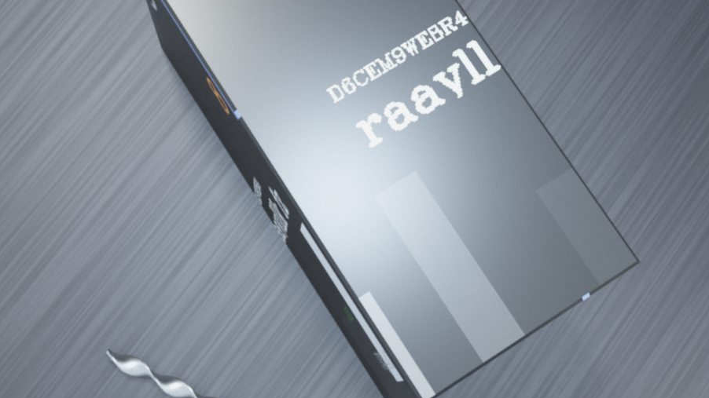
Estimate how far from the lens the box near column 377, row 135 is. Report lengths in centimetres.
22.6 cm

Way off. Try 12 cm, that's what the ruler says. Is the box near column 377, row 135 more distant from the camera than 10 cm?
Yes

